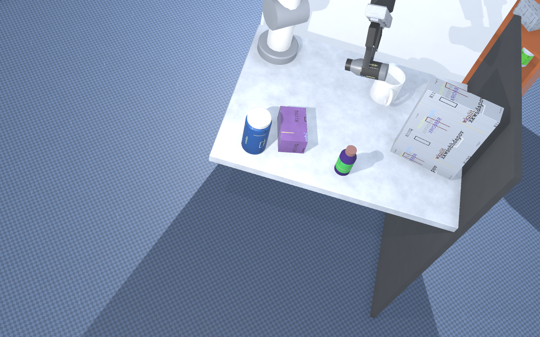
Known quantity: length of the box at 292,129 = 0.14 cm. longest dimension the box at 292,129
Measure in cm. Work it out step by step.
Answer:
0.14 cm can't be right, so I'll go by the picture.
Depth ≈ 159.7 cm
Edges: (291, 106), (293, 152)
Apparent size = √((293 − 291)² + (152 − 106)²) = 46 px
Focal length ≈ 550 px
True size = depth × apparent size ÷ focal length = 159.7 × 46 ÷ 550 = 13.4 cm
